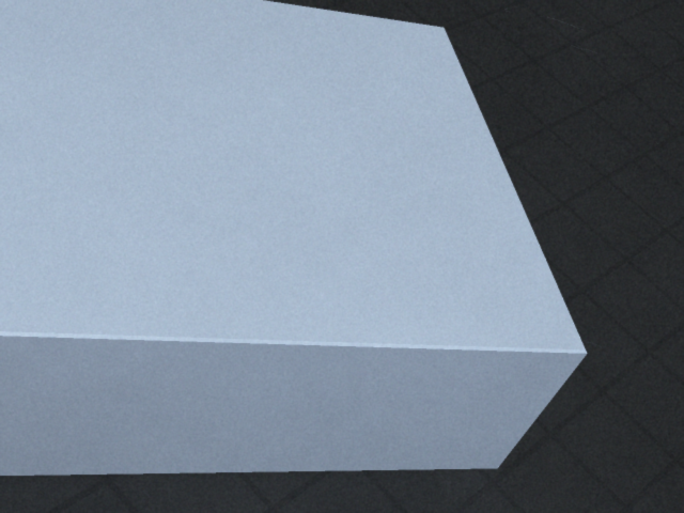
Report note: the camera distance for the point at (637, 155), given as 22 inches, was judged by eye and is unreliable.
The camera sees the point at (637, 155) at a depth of 23.7 inches.
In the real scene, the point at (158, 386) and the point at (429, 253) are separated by 3.9 inches, point to point.
